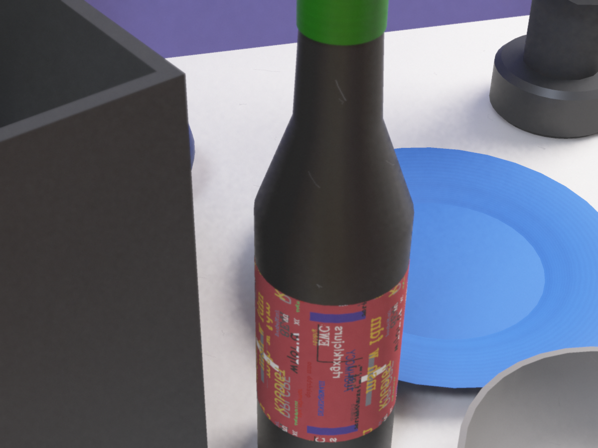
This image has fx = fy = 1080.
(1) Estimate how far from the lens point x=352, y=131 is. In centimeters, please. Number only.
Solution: 36.7
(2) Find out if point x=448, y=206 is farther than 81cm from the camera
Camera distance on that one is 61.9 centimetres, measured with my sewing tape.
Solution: no
